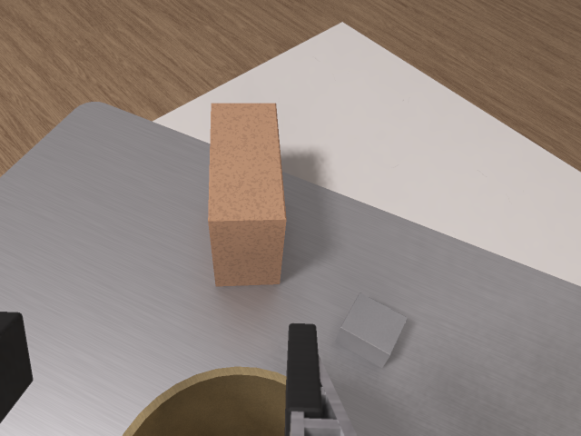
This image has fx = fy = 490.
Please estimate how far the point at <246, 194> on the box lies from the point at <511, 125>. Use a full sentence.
The Euclidean distance from the point at <246, 194> on the box to the point at <511, 125> measures 61.3 in.
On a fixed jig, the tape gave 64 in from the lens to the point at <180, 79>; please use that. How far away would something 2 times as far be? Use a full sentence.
It works out to 128 in.
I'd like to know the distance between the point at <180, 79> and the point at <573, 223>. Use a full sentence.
In the real scene, the point at <180, 79> and the point at <573, 223> are separated by 57.6 in, point to point.
